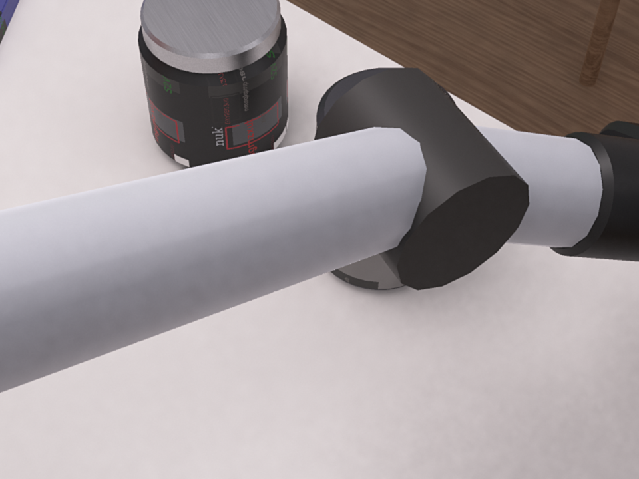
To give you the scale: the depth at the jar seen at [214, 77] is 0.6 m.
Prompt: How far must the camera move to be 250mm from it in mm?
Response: 350mm

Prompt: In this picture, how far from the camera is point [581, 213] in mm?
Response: 417mm

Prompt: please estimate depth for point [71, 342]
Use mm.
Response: 265mm

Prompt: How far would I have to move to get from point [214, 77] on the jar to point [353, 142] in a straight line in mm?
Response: 251mm

